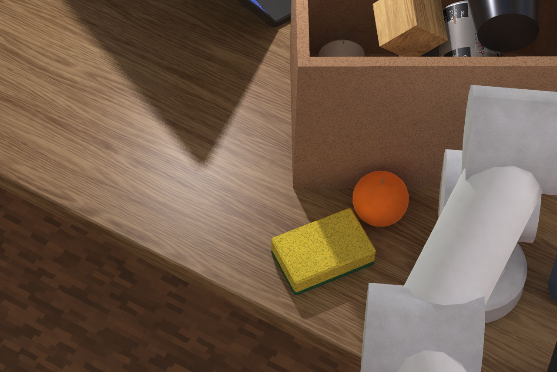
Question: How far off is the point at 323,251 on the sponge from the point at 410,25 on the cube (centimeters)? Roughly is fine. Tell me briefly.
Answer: About 26 centimetres, straight-line.

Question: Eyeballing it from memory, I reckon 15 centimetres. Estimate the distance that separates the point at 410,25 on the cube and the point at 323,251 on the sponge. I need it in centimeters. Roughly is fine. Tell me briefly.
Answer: Roughly 26 centimetres.

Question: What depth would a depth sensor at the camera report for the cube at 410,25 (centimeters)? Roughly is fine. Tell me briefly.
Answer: Depth: 175 centimetres.

